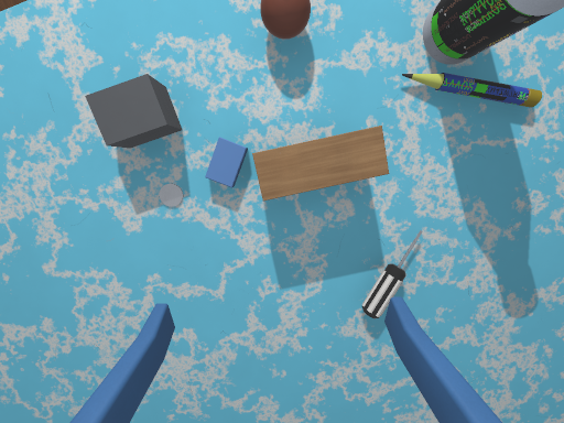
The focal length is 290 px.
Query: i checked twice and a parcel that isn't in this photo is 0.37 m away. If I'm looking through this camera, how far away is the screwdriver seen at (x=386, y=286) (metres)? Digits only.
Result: 0.291
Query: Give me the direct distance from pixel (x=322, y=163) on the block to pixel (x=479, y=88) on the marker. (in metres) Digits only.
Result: 0.172
